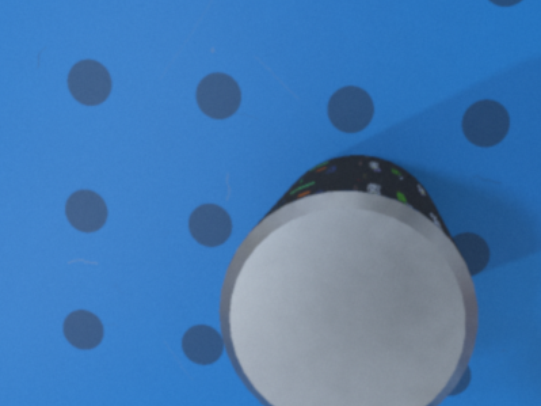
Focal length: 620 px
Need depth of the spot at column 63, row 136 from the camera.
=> 0.294 meters.
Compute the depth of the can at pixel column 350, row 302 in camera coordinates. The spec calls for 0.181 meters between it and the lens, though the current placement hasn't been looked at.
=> The can at pixel column 350, row 302 sits about 0.171 meters away.
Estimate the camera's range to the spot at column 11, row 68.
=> That's 0.292 meters.
